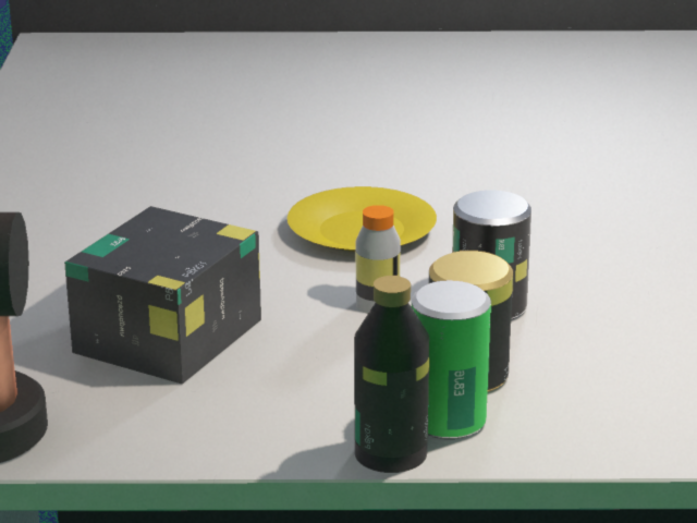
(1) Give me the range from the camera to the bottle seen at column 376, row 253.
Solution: 165 cm.
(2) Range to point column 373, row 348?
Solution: 139 cm.
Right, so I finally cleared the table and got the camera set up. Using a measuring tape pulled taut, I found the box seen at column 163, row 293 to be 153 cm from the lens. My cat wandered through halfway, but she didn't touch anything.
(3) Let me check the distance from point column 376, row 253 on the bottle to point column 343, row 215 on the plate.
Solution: It comes to 23 cm.
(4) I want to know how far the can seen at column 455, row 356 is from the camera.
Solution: The depth is 144 cm.
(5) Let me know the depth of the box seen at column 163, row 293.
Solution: It's 153 cm away.
